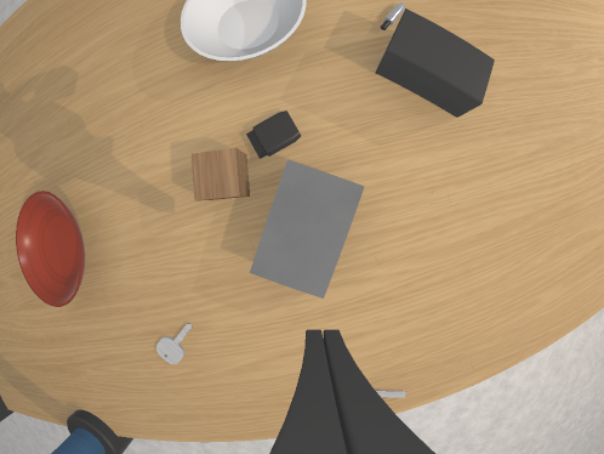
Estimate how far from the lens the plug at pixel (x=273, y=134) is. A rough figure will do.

9 inches

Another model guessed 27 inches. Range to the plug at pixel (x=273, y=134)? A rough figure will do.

9 inches

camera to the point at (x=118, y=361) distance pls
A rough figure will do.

10 inches

